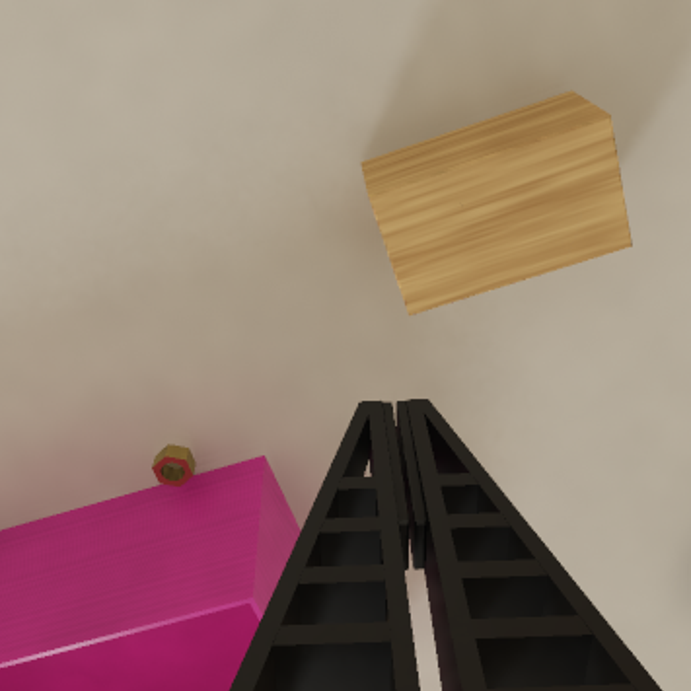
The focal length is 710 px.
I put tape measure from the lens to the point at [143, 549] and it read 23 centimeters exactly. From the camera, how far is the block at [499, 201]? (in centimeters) 17.5 centimeters
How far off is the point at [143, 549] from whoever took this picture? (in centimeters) 23 centimeters
